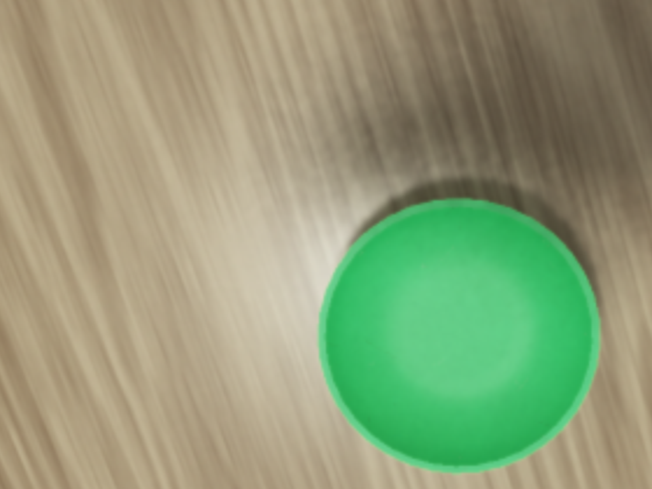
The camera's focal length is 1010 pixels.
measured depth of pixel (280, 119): 40.9 cm
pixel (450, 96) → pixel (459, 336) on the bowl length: 9.6 cm
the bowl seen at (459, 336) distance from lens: 40.8 cm
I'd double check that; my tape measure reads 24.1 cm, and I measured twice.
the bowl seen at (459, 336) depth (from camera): 24.1 cm
